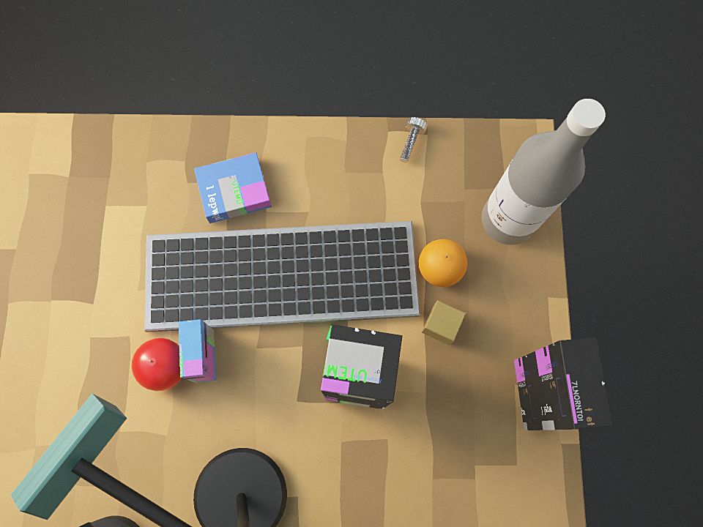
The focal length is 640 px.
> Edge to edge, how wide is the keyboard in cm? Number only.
12.9
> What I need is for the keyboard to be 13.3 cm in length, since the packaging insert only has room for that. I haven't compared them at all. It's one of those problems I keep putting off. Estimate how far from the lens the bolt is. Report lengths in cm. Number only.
89.9
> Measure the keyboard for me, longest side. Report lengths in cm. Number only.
35.6
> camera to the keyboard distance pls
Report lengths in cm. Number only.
84.9
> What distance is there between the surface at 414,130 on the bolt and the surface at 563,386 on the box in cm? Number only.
41.5
